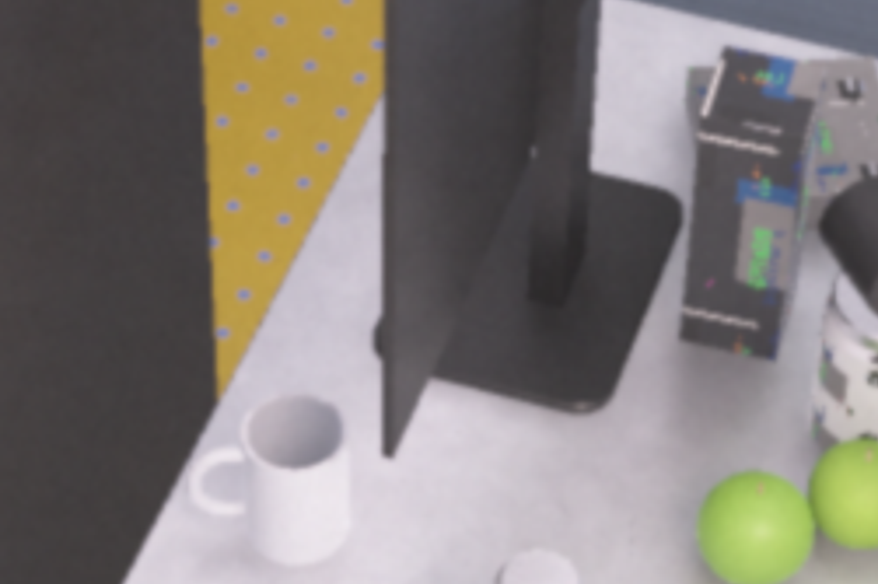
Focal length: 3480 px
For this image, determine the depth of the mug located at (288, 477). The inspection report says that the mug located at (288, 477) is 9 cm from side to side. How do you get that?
Actual size = 9.0 cm (as stated)
Edge pixels: (243, 433), (344, 535)
Size in the image = √((344 − 243)² + (535 − 433)²) = 144 px
Depth = focal length × actual size ÷ size in the image = 3480 × 9.0 ÷ 144 = 217.5 cm
